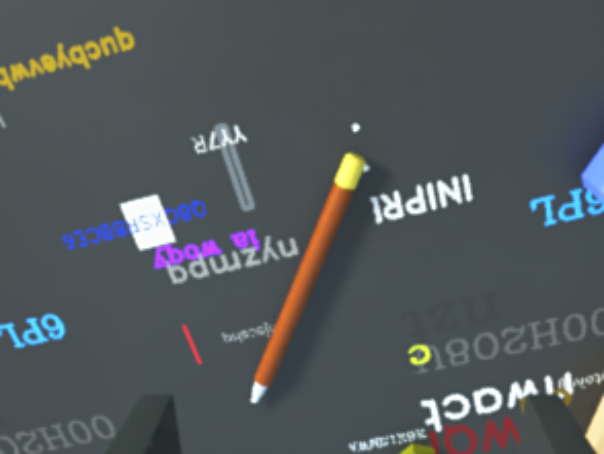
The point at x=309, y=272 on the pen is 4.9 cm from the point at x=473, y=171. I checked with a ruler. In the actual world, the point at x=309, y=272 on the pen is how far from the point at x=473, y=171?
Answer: According to the information above, 4.9 cm.
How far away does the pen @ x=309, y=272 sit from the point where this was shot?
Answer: It's 16 cm away.
